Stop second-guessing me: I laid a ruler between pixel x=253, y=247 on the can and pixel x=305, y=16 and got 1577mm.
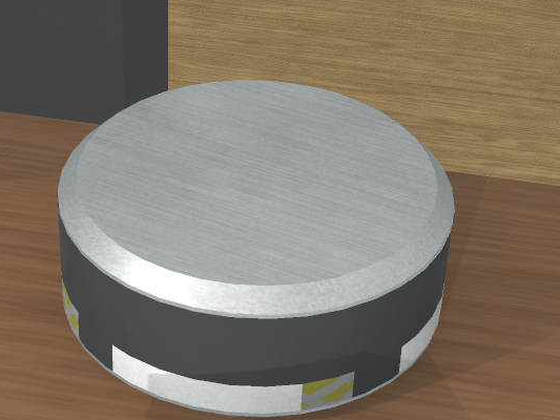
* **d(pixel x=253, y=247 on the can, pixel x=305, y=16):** 1577mm
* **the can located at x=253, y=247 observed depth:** 286mm
